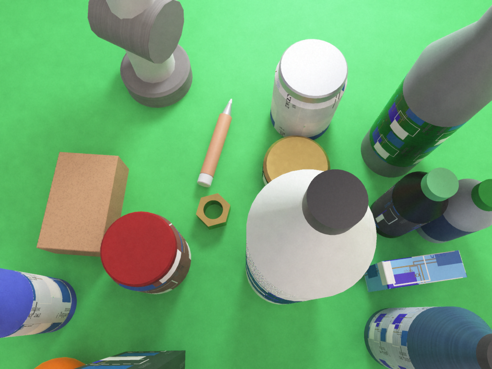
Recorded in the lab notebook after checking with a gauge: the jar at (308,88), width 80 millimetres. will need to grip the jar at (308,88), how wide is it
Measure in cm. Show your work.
Real size ≈ 8.0 cm, as given
Answer: 8.0 cm
